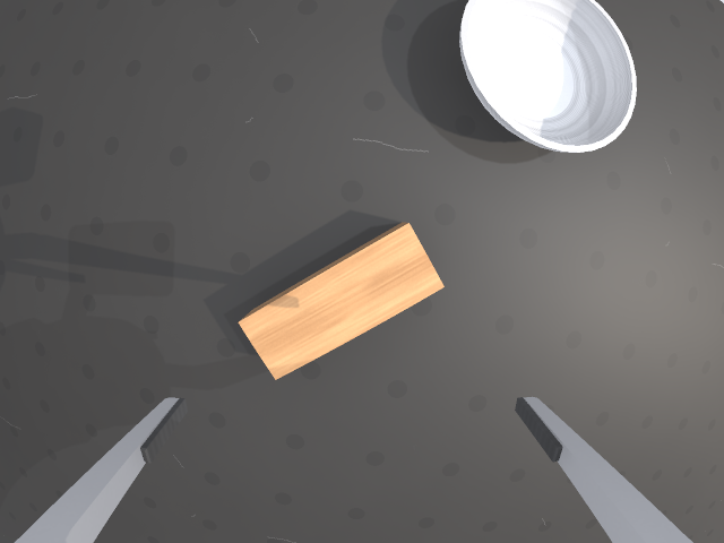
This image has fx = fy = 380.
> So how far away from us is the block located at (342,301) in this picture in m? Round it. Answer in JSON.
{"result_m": 0.16}
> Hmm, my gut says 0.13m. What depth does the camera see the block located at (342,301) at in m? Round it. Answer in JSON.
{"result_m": 0.16}
